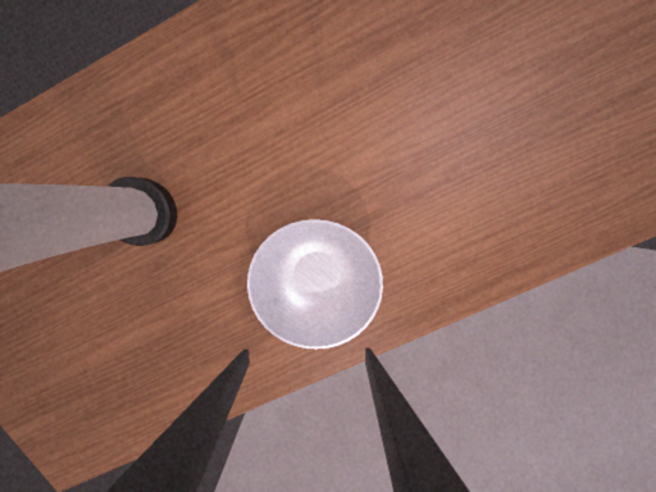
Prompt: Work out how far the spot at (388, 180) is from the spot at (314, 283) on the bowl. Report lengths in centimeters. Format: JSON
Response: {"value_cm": 17.7}

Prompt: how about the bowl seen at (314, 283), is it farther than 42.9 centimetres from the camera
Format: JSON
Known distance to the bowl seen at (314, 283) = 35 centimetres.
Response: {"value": false}

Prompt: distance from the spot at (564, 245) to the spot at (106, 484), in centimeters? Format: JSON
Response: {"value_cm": 212.8}

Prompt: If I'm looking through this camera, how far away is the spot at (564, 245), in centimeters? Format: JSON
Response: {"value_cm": 34.5}

